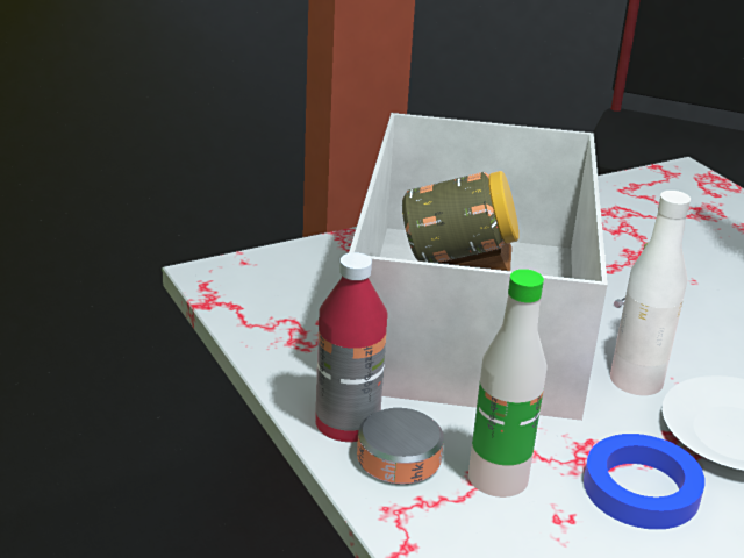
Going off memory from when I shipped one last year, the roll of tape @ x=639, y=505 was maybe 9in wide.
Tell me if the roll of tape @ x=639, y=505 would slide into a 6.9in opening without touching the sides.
yes
